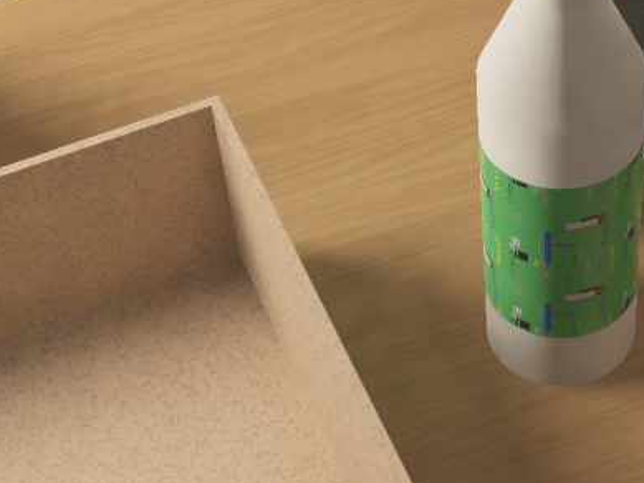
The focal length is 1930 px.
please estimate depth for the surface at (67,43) About 1.179 meters.
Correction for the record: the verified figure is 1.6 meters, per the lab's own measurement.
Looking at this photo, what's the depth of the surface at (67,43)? Depth: 1.6 meters.
